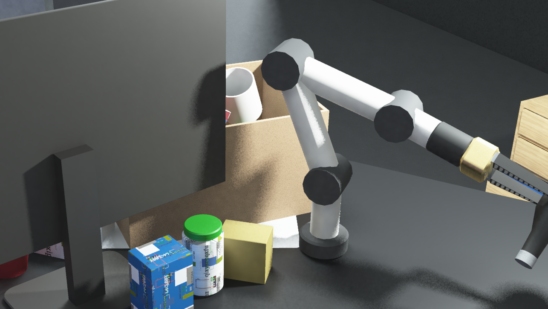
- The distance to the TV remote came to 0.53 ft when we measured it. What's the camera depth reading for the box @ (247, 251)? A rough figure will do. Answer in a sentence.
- Along the camera's viewing axis, the box @ (247, 251) is 4 ft out.
